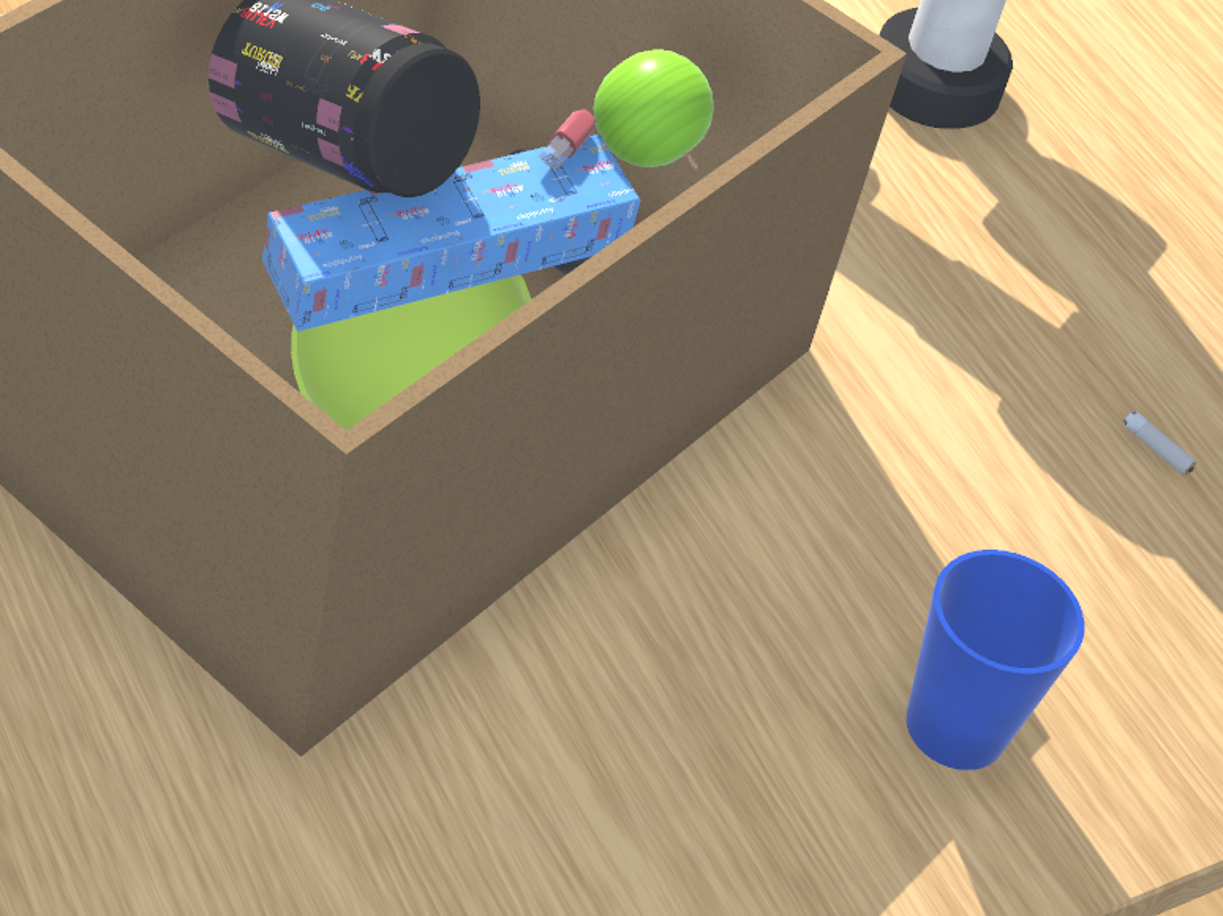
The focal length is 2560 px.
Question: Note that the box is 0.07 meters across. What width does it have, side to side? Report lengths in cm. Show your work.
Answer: Physical span ~ 7.0 cm, as given
So the width is 7.0 cm.
